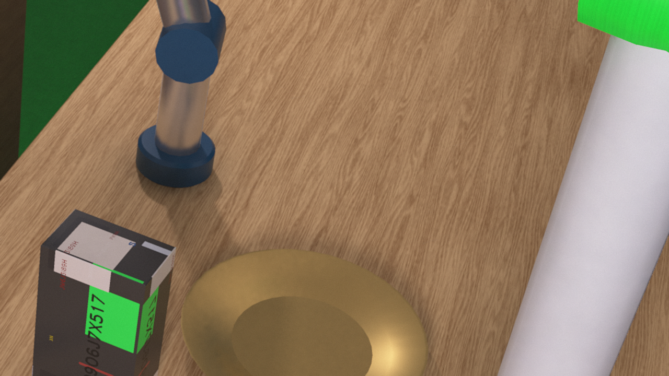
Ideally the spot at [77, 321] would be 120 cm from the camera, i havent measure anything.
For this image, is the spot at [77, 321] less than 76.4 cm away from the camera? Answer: No.
